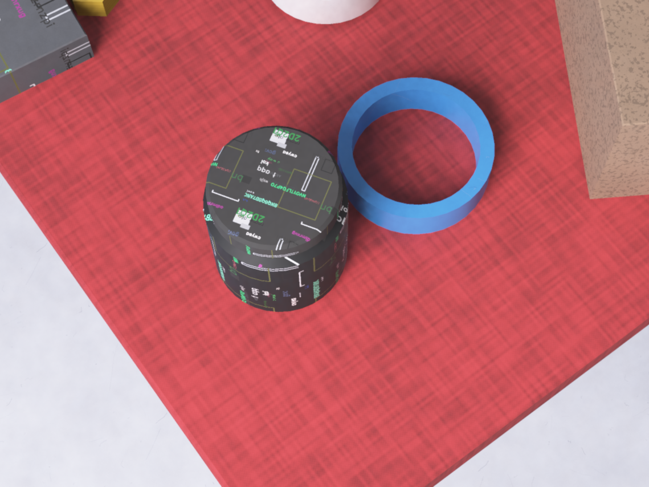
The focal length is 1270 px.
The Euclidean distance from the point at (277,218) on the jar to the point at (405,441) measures 151 millimetres.
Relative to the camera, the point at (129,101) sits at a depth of 794 millimetres.
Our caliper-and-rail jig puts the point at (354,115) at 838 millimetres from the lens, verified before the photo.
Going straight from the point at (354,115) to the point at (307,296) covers 129 millimetres.
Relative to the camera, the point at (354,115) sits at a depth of 838 millimetres.
